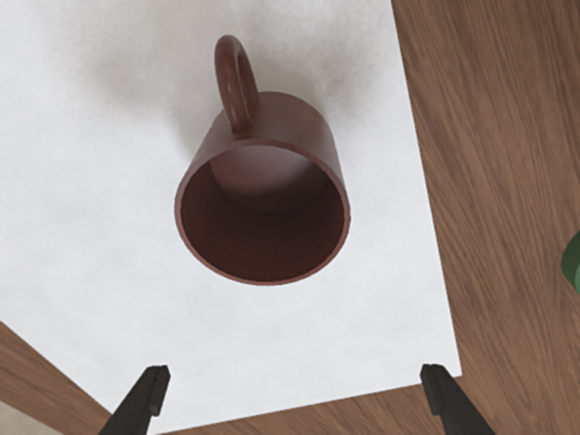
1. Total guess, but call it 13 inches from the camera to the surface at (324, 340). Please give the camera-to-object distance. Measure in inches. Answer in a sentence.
The surface at (324, 340) is at a depth of 13.4 inches.
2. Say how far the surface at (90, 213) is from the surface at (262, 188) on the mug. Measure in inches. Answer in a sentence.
As the crow flies, the surface at (262, 188) on the mug to the surface at (90, 213) is 5.1 inches.
